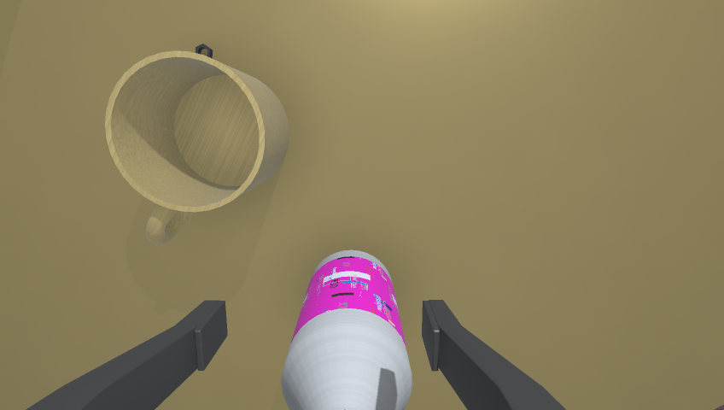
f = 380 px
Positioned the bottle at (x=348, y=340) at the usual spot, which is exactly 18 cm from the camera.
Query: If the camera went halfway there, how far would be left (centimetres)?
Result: That would be 9 cm.
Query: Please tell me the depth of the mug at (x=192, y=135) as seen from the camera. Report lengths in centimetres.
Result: Seen from the camera, the mug at (x=192, y=135) lies at a depth of 27.3 cm.
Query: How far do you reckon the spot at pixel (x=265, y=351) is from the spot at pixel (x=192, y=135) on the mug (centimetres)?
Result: The spot at pixel (x=192, y=135) on the mug and the spot at pixel (x=265, y=351) are 17.8 cm apart.
